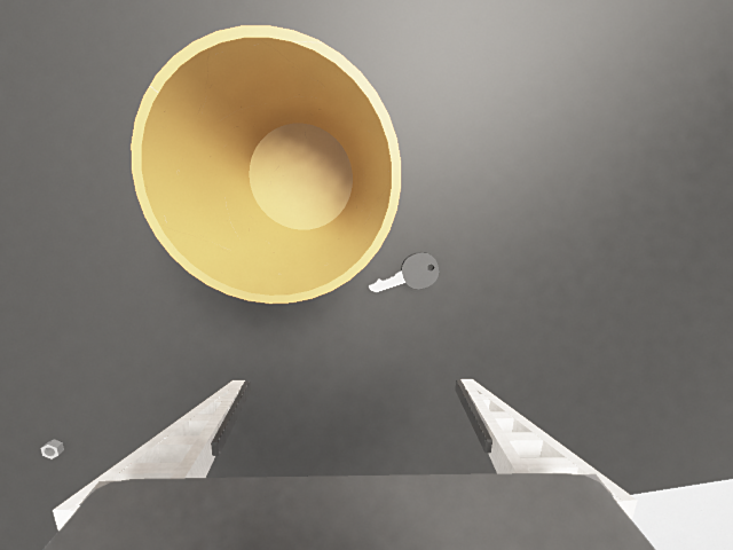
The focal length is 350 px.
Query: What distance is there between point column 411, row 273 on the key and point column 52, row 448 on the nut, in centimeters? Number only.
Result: 26
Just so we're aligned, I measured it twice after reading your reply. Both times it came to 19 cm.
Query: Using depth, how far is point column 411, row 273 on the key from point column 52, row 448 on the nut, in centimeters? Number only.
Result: 19
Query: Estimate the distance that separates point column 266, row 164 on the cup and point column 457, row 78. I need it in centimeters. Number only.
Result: 8
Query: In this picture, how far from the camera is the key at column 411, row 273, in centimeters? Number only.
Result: 15
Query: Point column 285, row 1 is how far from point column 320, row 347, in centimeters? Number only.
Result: 13
